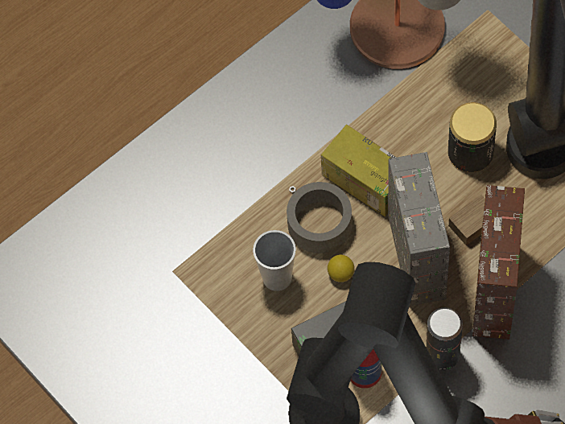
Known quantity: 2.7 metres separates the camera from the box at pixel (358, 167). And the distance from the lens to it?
2.7 metres
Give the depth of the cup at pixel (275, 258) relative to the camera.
2.69 metres
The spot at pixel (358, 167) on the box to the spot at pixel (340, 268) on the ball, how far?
0.13 metres
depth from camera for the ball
2.67 metres
